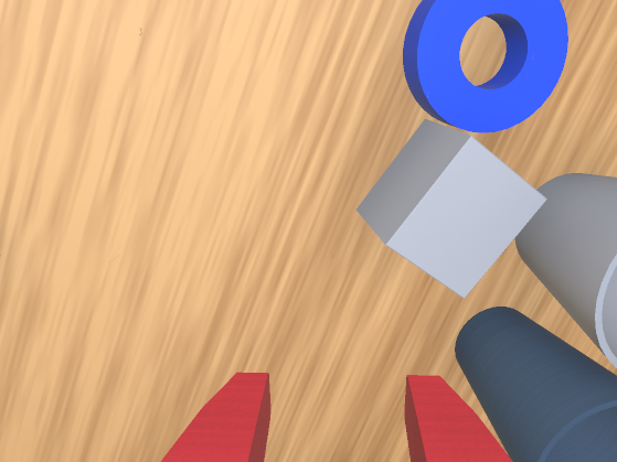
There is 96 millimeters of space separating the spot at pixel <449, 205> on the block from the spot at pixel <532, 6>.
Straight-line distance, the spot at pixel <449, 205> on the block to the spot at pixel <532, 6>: 96 millimeters.
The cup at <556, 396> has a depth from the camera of 221 millimeters.
